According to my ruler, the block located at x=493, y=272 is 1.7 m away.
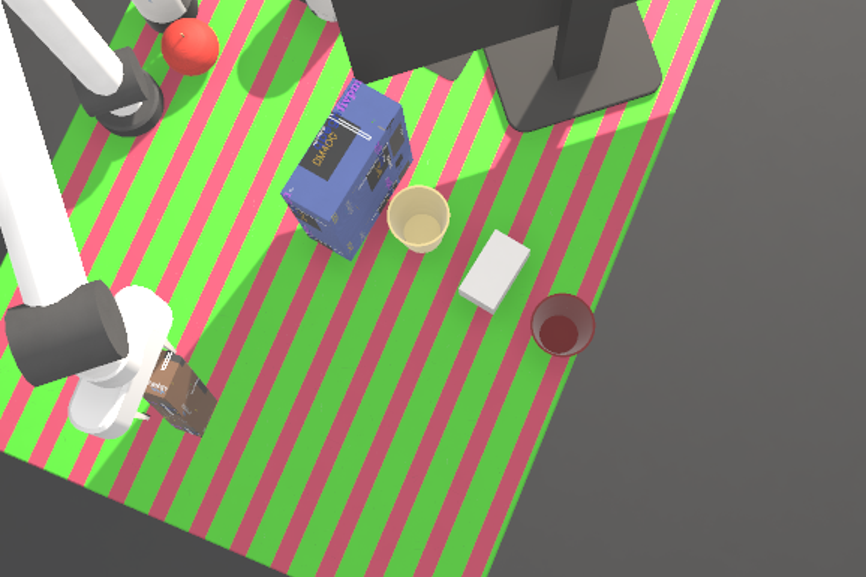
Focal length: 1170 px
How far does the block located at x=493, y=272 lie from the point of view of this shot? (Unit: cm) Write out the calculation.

Depth = 170.0 cm (your figure)
So the depth is 170.0 cm.
